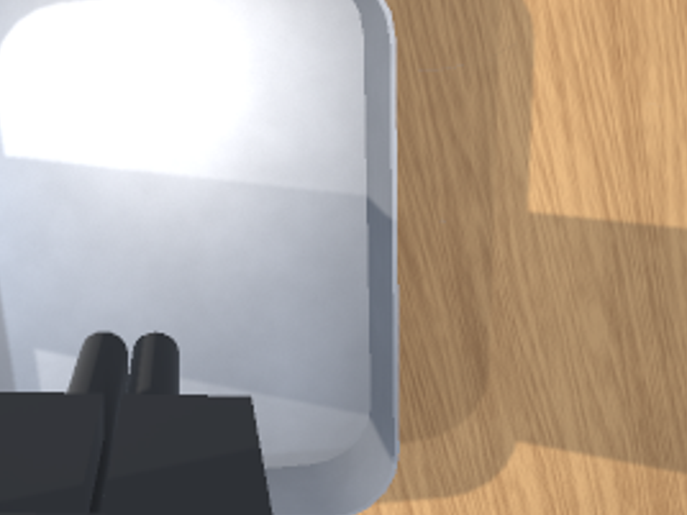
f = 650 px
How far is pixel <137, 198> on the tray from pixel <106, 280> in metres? Approx. 0.046 metres.
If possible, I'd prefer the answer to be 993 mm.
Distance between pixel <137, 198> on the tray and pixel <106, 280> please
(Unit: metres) Approx. 0.046 metres.
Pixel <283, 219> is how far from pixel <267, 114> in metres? Approx. 0.054 metres.
